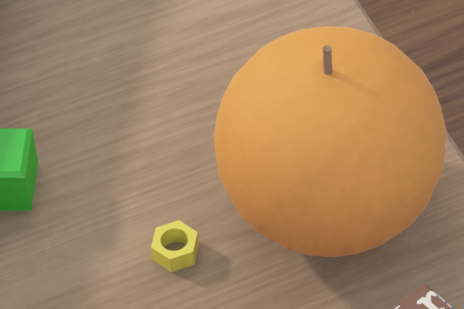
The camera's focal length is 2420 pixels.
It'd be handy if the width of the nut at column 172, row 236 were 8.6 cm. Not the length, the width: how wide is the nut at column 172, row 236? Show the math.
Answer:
Depth ≈ 72.6 cm
Opposite edges: (153, 241), (196, 251)
Apparent size = sqrt((196 - 153)^2 + (251 - 241)^2) = 44 px
True size = depth * apparent size / focal length = 72.6 * 44 / 2420 = 1.3 cm
